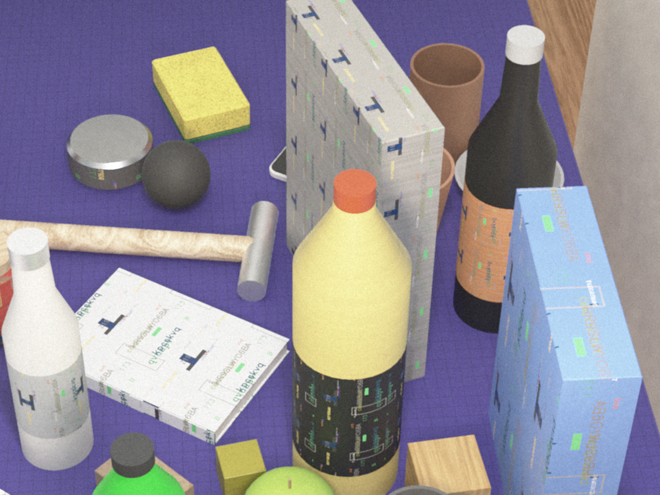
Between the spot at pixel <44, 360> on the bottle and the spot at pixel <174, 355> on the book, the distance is 0.186 m.
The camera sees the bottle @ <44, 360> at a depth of 1.251 m.
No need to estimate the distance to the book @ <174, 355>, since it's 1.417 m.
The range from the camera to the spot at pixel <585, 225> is 1.188 m.
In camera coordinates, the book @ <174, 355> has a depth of 1.417 m.
